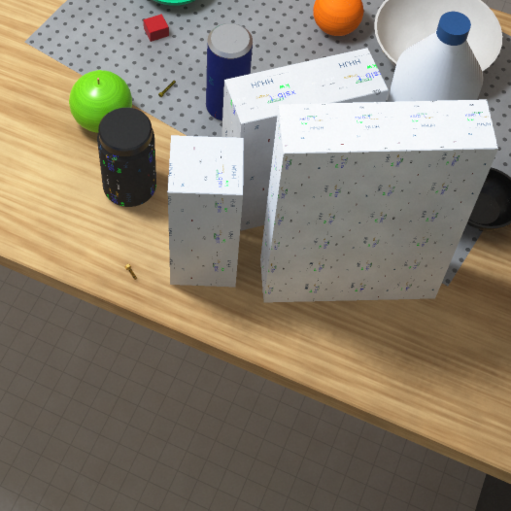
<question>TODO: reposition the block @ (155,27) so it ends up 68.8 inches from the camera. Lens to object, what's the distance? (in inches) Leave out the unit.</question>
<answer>56</answer>
